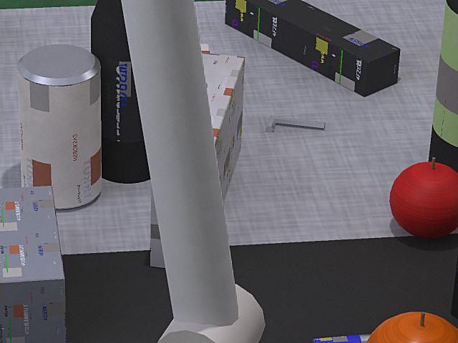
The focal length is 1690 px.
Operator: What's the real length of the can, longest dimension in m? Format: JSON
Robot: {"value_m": 0.13}
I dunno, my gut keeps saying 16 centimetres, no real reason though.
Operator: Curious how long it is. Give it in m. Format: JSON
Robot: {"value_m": 0.13}
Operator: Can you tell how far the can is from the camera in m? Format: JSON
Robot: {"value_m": 1.33}
